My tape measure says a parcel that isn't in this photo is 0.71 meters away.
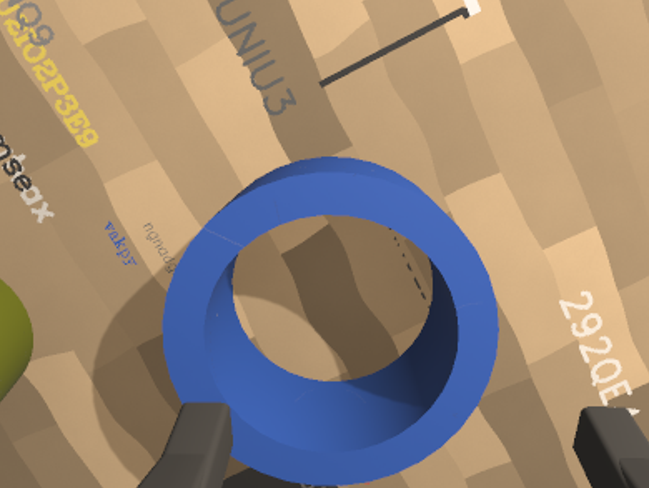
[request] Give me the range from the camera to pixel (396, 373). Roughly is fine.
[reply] roughly 0.21 meters
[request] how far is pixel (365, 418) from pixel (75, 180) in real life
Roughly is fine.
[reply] roughly 0.13 meters
